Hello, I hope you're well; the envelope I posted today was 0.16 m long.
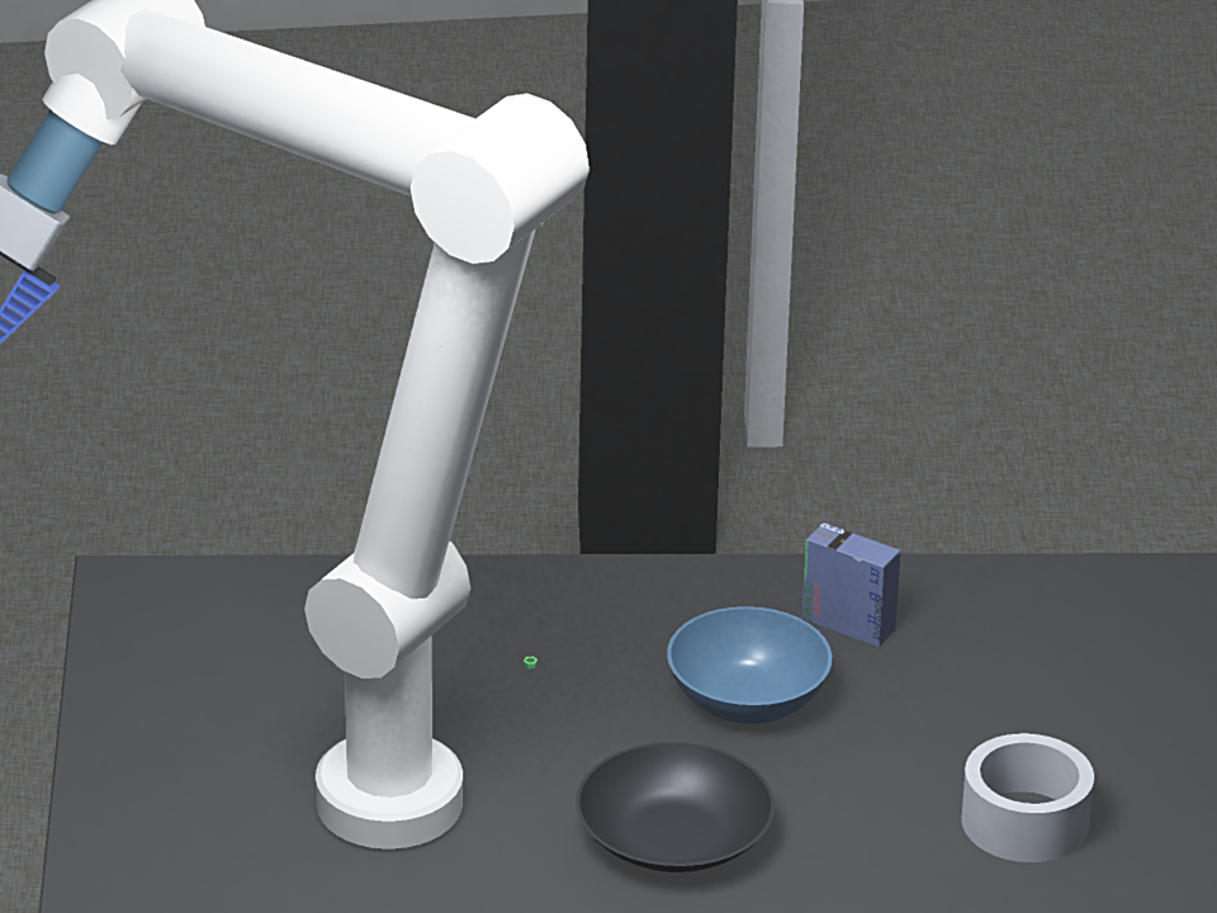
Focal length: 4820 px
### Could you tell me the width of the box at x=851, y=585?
0.08 m

